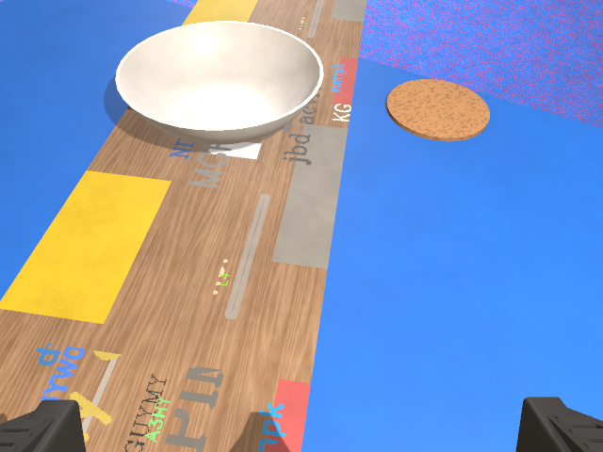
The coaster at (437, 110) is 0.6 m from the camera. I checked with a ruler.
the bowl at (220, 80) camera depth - 0.62 m
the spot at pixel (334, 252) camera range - 0.46 m
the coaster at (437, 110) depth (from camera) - 0.6 m
